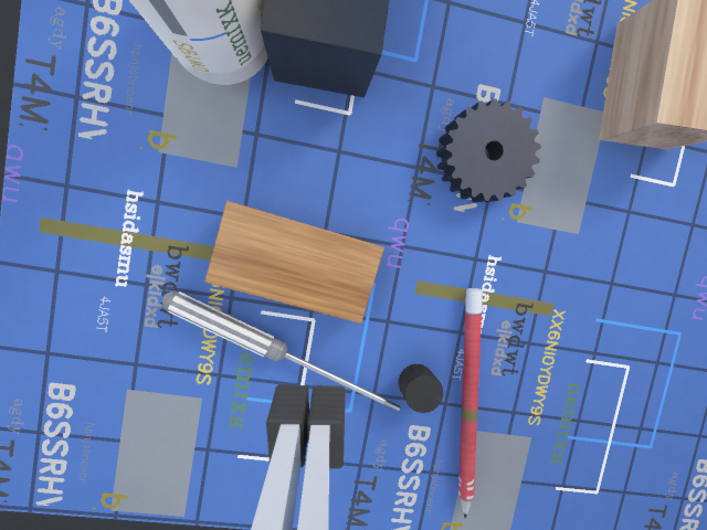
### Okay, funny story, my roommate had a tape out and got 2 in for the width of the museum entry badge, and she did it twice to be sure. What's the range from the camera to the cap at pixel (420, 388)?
Its depth is about 8.1 in.

